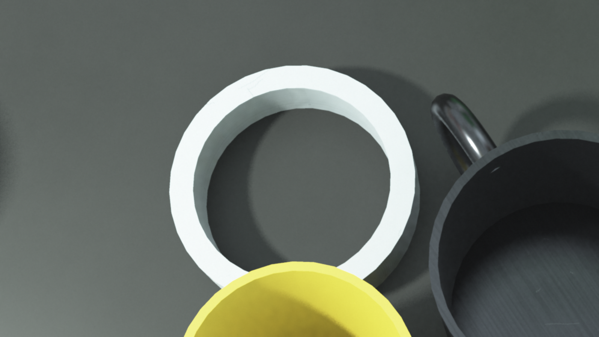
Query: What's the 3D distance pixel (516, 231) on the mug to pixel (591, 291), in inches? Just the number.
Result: 1.4
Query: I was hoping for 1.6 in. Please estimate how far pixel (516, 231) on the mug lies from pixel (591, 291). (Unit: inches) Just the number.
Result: 1.4
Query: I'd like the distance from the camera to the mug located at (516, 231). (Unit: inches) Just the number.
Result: 21.4
